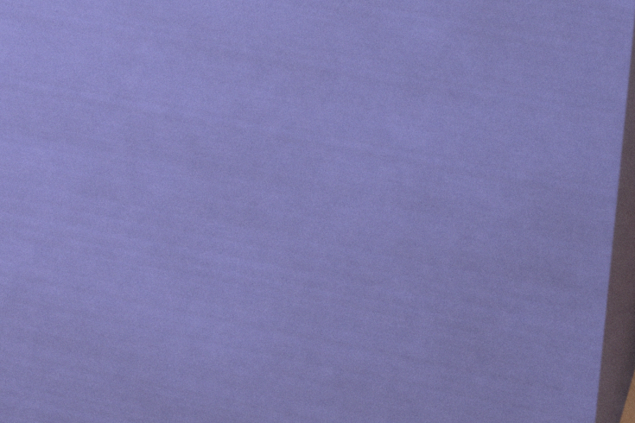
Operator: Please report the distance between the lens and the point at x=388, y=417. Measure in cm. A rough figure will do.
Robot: 54 cm
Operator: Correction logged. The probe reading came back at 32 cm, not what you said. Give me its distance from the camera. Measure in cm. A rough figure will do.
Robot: 32 cm
